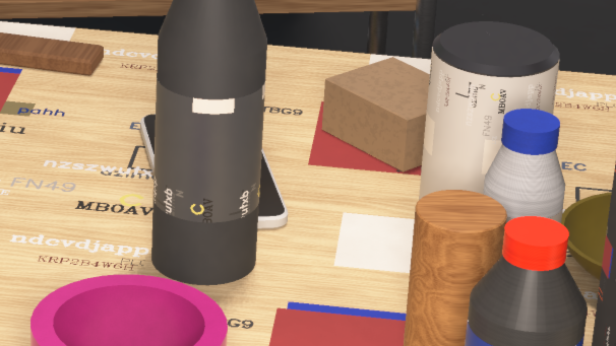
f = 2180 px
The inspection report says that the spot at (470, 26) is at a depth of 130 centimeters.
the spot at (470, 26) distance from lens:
130 centimeters
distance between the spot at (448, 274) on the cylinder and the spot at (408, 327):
4.9 centimeters
